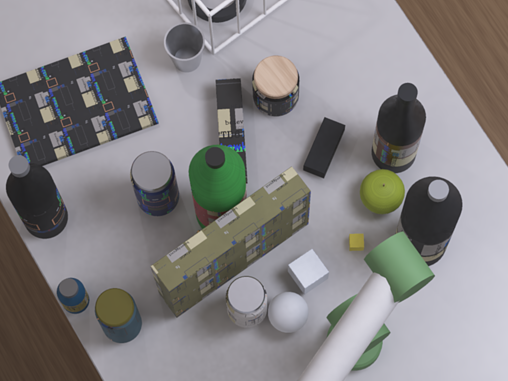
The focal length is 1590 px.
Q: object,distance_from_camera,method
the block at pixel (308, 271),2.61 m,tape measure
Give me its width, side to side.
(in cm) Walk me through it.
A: Depth ≈ 261.0 cm (given)
Endpoints: (294, 280), (321, 262)
Size in the image = √((321 − 294)² + (280 − 262)²) = 32 px
True size = depth × size in the image ÷ focal length = 261.0 × 32 ÷ 1590 = 5.3 cm
